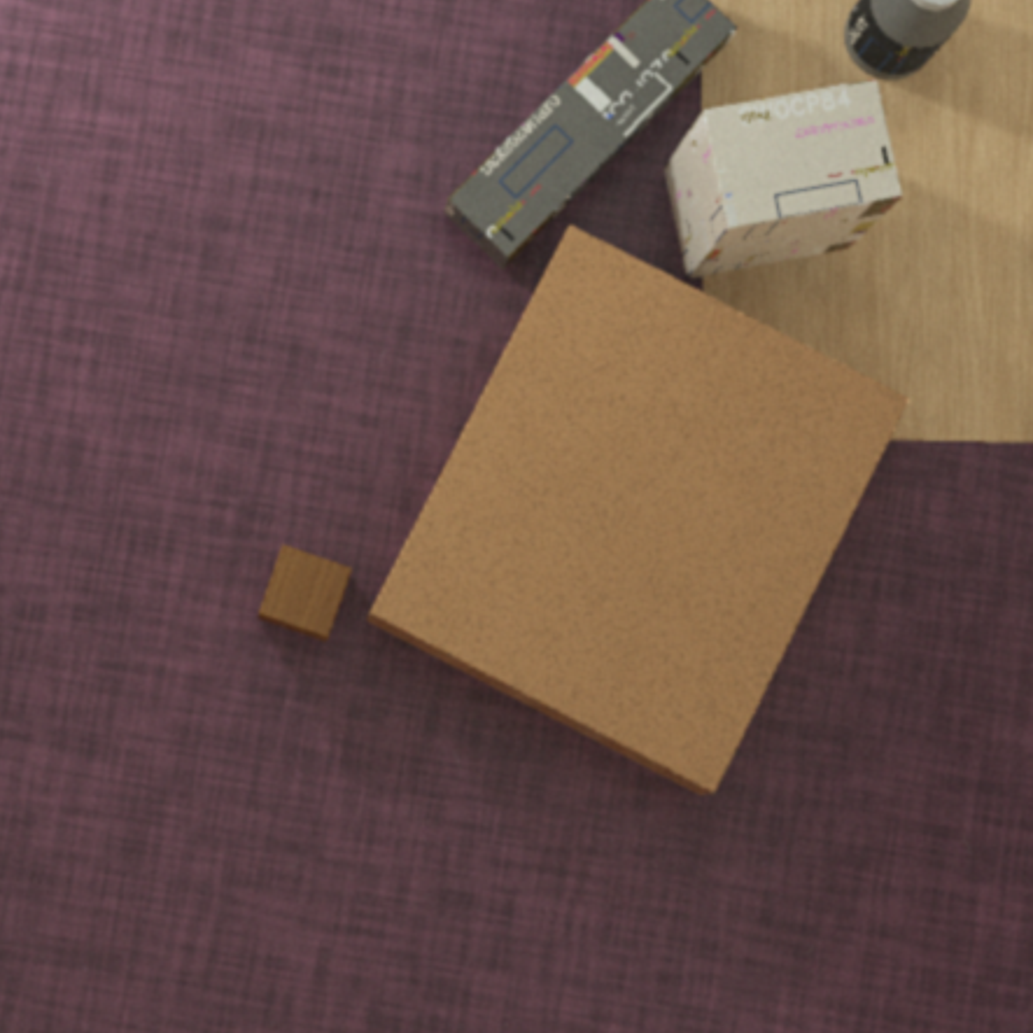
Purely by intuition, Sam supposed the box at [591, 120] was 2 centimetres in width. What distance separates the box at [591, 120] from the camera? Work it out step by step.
Real size ≈ 4.7 cm
Endpoints: (559, 88), (622, 151)
Size in the image = √((622 - 559)² + (151 - 88)²) = 89 px
Focal length ≈ 3500 px
Depth = focal length × real size / size in the image = 3500 × 4.7 / 89 = 184.8 cm
